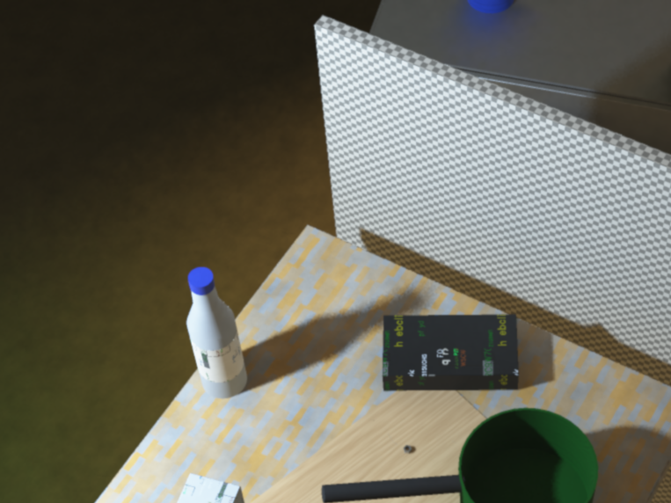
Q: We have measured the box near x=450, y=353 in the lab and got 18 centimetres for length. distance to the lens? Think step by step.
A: Real size: about 18.0 cm, as given
Endpoints: (382, 353), (517, 352)
Size in the image = sqrt((517 - 382)^2 + (353 - 352)^2) = 135 px
Focal length: about 1530 px
Distance = focal length * real size / size in the image = 1530 * 18.0 / 135 = 204.0 cm
